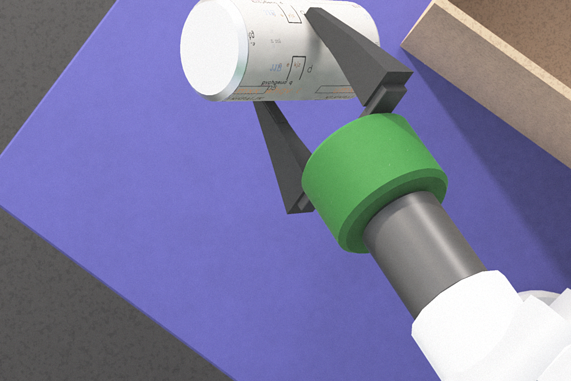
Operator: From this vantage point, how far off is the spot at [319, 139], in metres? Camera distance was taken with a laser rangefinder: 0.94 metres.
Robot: 0.94 metres
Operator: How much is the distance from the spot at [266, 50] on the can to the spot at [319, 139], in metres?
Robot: about 0.262 metres
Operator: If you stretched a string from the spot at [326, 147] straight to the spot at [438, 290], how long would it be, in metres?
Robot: about 0.092 metres
